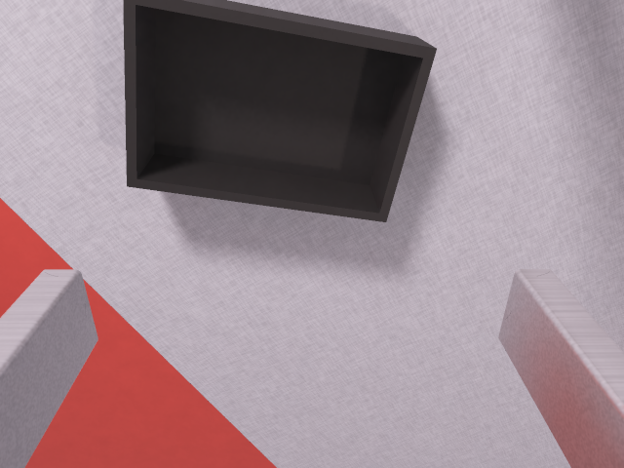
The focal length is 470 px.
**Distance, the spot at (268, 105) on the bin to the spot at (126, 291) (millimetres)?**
roughly 257 millimetres

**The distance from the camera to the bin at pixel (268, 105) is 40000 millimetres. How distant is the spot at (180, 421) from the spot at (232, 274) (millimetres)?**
roughly 1425 millimetres

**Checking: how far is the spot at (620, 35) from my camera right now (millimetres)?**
roughly 397 millimetres

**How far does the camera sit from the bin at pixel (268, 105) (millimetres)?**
I think there's been a mix-up: it looks like 410 millimetres, not 40000 millimetres.

